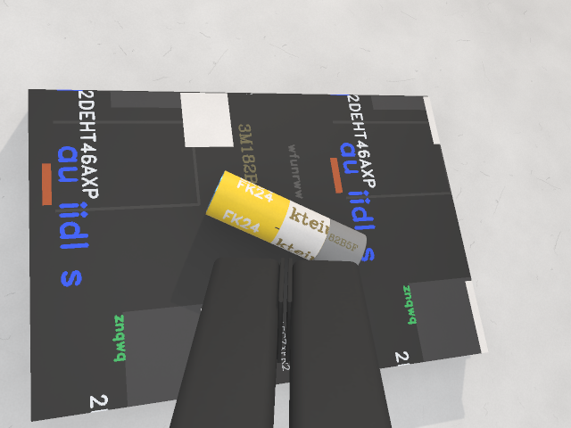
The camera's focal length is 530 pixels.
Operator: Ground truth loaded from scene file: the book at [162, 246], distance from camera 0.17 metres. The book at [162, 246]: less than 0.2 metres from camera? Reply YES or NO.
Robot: YES
